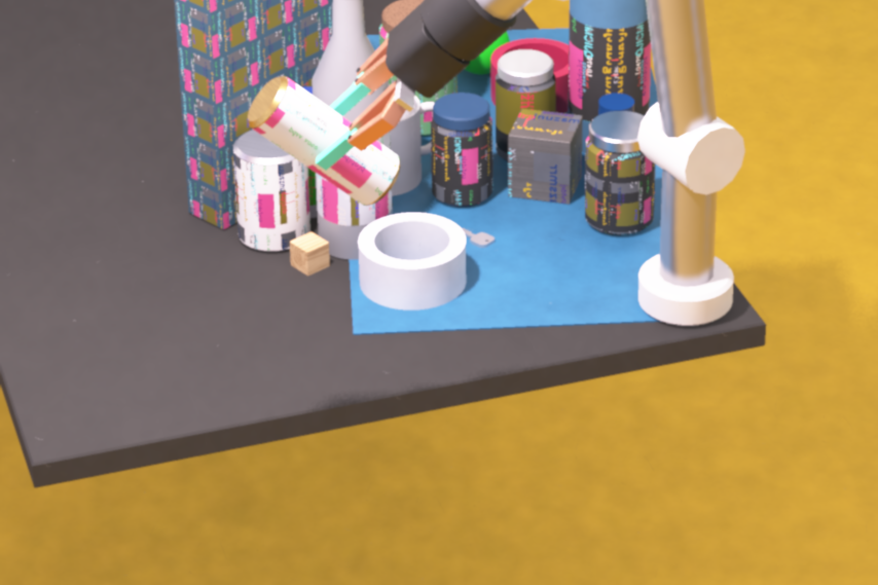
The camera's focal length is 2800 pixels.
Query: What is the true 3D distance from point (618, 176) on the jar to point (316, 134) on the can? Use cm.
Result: Estimated: 52 cm.
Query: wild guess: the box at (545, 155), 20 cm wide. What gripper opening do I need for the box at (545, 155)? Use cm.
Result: The box at (545, 155): about 8 cm.
